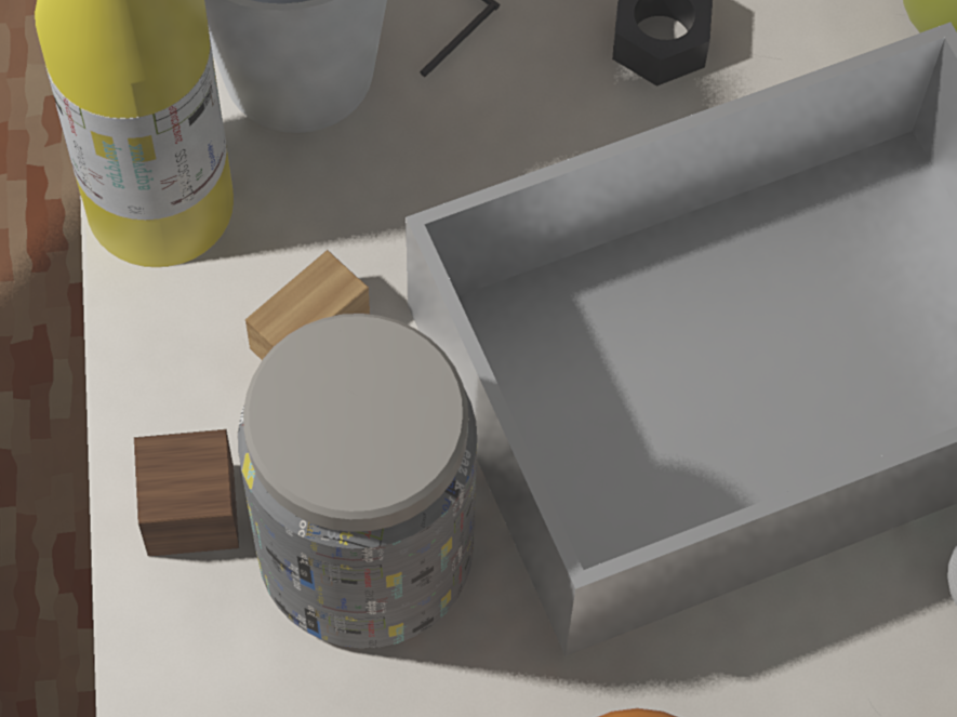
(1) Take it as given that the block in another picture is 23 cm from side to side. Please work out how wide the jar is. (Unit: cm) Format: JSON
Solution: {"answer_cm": 7.8}
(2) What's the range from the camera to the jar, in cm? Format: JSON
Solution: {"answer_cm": 80.5}
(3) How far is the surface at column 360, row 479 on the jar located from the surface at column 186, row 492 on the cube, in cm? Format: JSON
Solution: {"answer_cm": 12}
